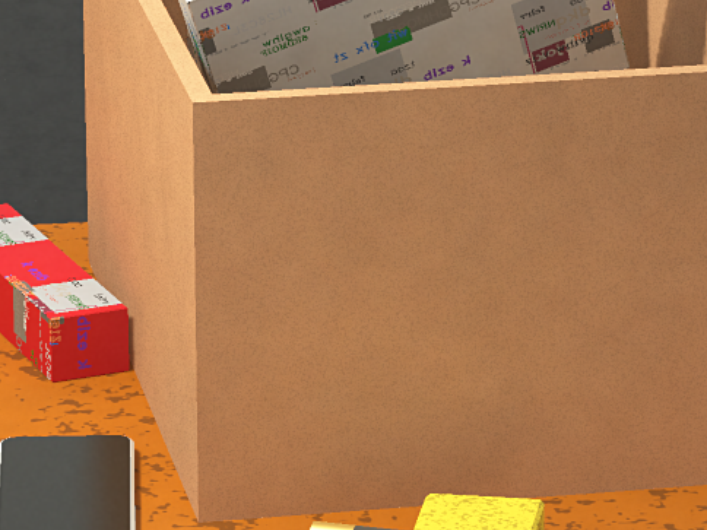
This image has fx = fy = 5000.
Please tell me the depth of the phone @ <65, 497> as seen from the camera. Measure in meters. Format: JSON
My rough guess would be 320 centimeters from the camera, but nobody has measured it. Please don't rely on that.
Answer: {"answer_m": 2.51}
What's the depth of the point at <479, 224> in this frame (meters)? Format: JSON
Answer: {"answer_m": 2.47}
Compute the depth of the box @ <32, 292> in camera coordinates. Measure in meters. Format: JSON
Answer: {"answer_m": 2.71}
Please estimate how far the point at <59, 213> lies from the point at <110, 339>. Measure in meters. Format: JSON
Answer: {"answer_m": 2.93}
